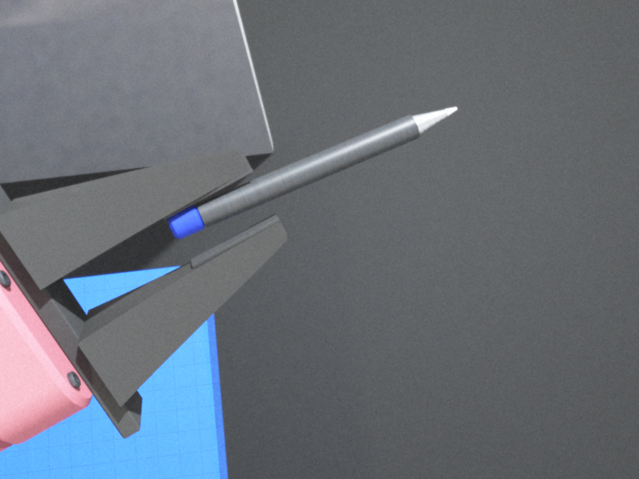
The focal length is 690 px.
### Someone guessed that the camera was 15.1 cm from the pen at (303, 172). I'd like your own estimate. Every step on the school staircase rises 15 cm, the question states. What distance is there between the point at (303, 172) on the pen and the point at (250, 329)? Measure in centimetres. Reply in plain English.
93.9 cm or so.

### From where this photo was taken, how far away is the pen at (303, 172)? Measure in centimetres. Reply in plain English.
I'd say 20.9 cm.

